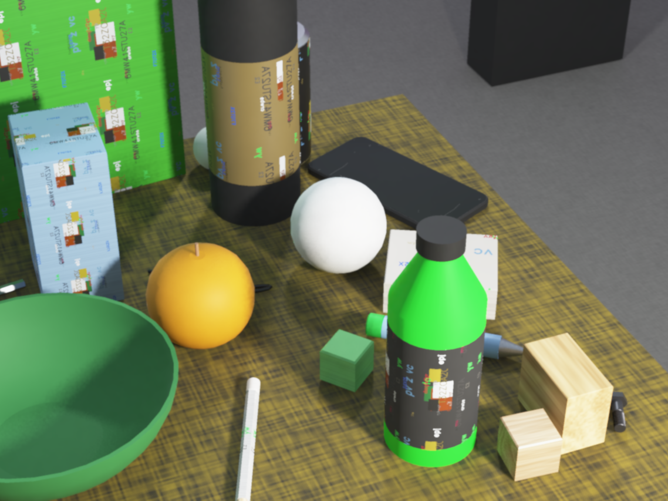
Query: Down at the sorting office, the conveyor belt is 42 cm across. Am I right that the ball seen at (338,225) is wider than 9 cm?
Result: No
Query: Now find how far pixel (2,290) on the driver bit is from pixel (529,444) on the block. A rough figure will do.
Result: 42 cm
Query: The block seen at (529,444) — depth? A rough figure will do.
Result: 80 cm
